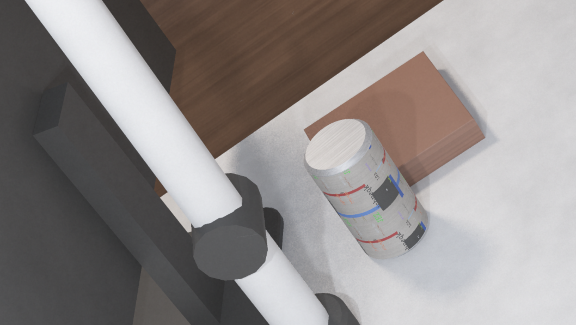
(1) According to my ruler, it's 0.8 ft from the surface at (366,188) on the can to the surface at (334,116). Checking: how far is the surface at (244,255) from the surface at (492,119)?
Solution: 1.3 ft
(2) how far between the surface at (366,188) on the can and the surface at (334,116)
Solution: 0.8 ft
